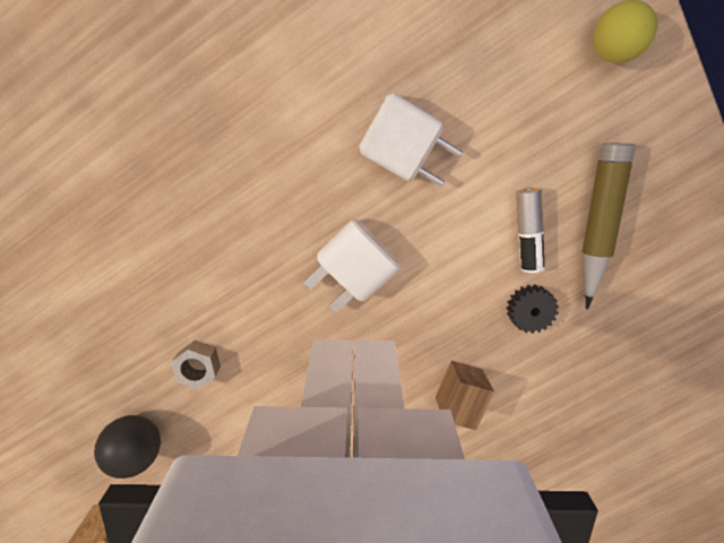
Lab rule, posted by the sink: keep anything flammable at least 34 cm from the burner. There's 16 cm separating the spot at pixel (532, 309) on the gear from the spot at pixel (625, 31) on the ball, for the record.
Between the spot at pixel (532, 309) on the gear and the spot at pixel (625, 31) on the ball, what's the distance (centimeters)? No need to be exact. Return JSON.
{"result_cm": 16}
